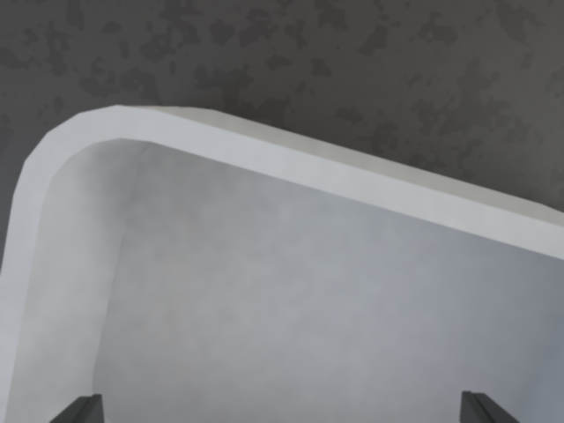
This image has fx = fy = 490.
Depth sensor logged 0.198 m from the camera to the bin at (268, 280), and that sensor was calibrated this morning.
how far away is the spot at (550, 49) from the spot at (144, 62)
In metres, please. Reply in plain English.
Straight line: 0.151 m.
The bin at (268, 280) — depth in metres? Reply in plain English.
The depth is 0.198 m.
